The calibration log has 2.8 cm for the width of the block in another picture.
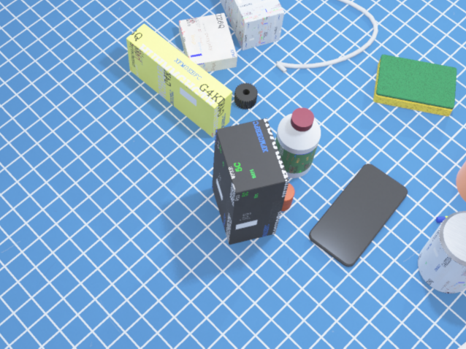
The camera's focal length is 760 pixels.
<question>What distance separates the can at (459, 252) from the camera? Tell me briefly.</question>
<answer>About 92.5 cm from the camera.</answer>
